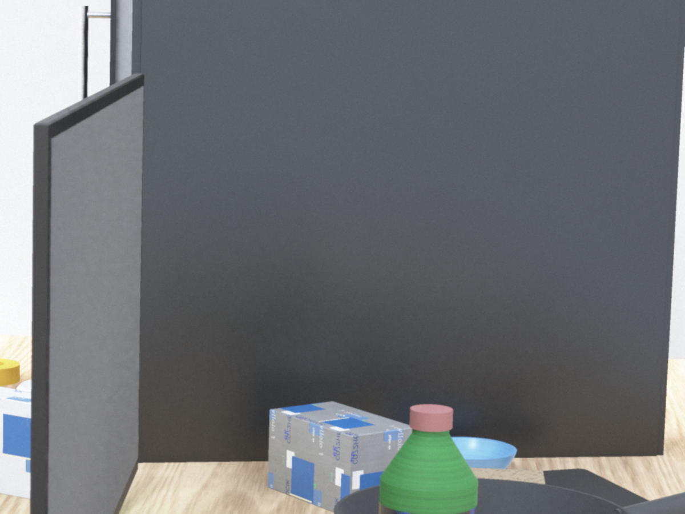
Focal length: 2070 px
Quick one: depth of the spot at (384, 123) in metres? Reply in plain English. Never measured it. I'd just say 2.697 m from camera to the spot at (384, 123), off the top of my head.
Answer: Close to 1.95 m.
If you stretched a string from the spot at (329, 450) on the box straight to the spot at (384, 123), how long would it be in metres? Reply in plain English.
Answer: Roughly 0.335 m.
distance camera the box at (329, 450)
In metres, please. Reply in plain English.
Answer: Roughly 1.797 m.
